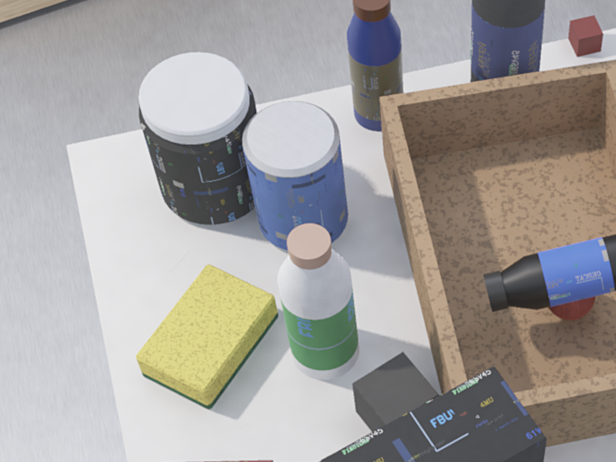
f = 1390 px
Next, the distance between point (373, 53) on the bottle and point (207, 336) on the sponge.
265 mm
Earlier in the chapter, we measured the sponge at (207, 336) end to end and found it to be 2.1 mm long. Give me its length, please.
2.1 mm can't be right. It looks like about 102 mm.
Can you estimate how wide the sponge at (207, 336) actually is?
69 mm
